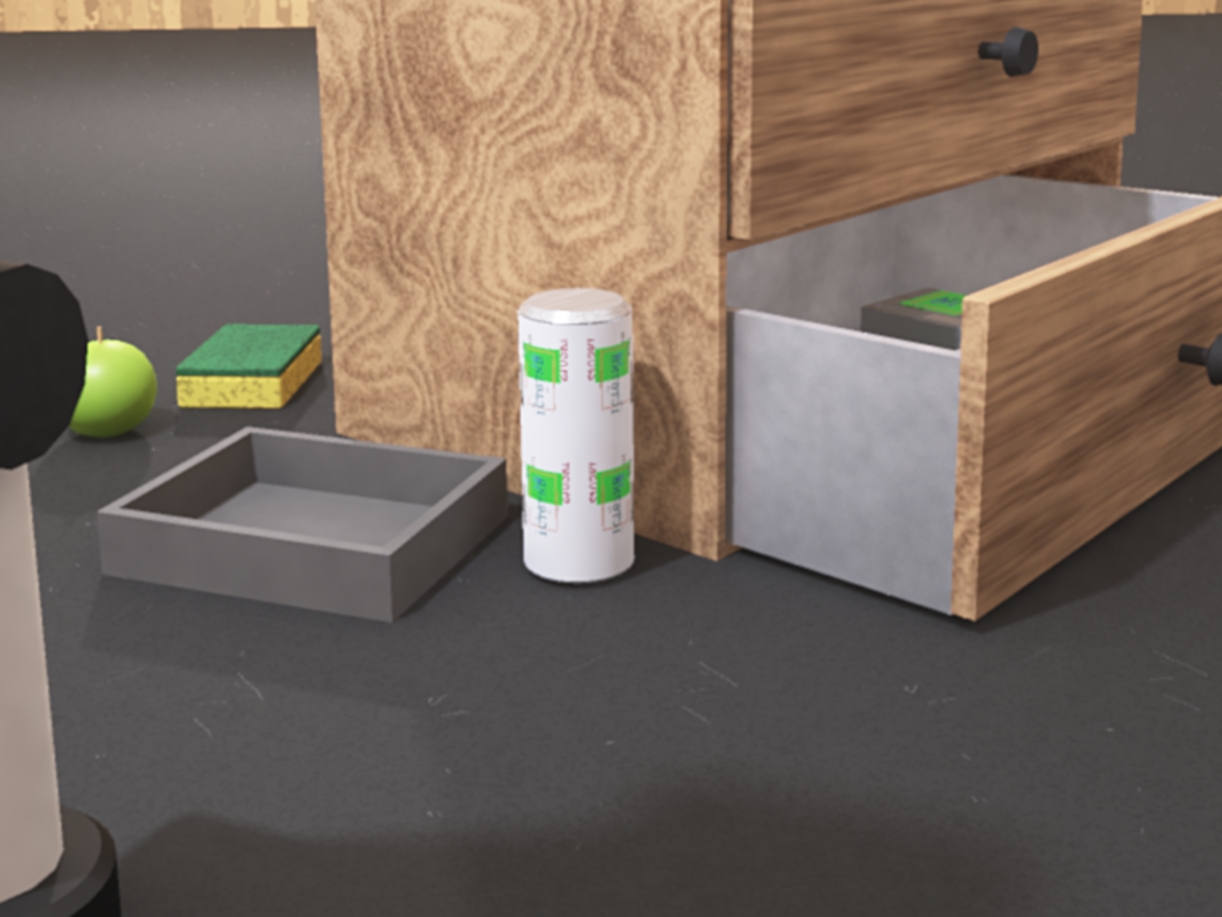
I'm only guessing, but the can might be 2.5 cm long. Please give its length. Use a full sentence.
The span of the can along its longest direction is 13.9 cm.
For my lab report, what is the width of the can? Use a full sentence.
Measured across, the can comes to 5.2 cm.
